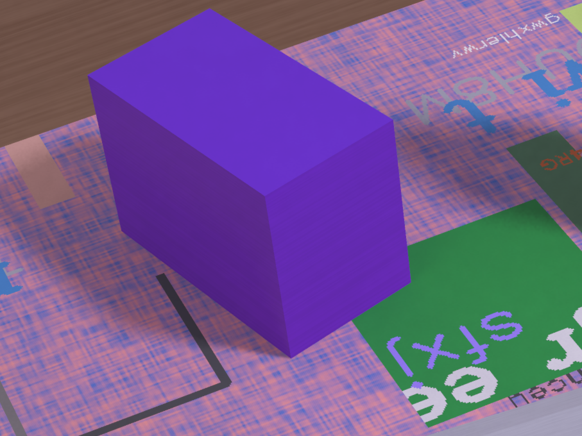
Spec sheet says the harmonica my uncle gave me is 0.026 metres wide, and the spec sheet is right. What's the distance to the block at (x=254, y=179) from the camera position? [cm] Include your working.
Actual size ~ 13.2 cm
Endpoints: (108, 63), (404, 286)
Apparent size = sqrt((404 - 108)**2 + (286 - 63)**2) = 371 px
Focal length ~ 2200 px
Depth = focal length * actual size / apparent size = 2200 * 13.2 / 371 = 78.3 cm
